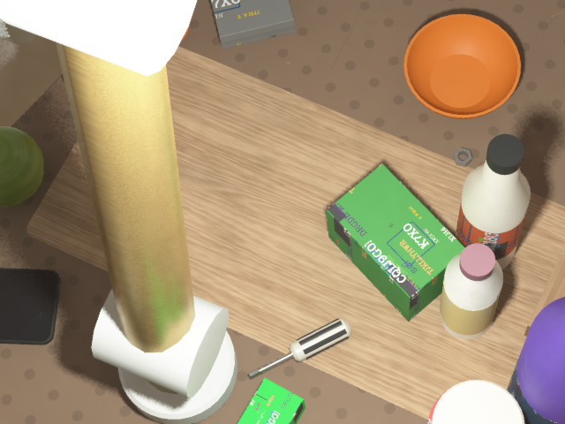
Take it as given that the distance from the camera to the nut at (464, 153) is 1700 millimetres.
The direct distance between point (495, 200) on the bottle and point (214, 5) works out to 520 millimetres.
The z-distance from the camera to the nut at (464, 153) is 1700 millimetres.
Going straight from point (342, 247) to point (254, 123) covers 213 millimetres.
